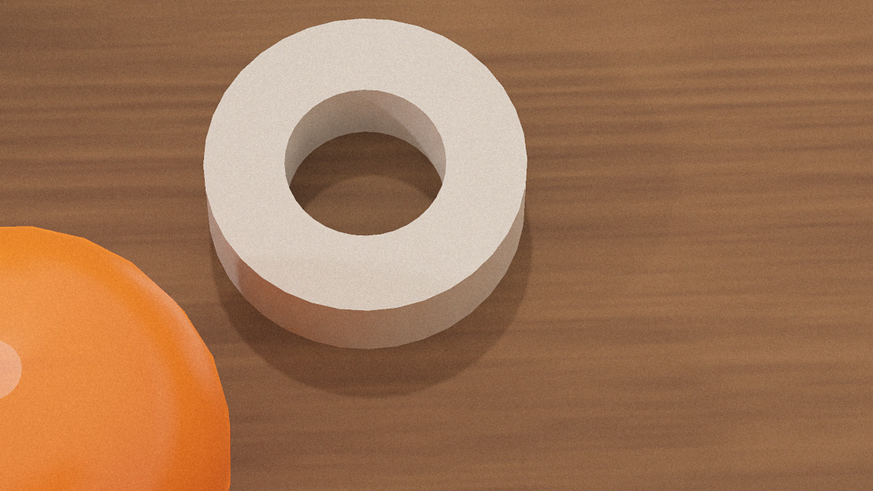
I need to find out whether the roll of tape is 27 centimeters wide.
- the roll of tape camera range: 83.4 centimeters
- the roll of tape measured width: 6.3 centimeters
